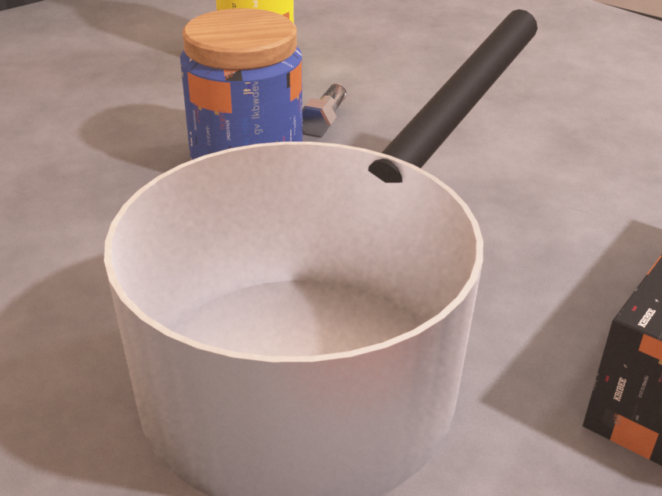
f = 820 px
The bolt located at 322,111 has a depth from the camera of 63 cm.
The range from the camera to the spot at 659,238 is 53.8 cm.
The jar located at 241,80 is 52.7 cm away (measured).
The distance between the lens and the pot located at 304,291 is 48.2 cm.
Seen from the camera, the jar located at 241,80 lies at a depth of 52.7 cm.
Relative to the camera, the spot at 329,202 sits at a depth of 45.8 cm.
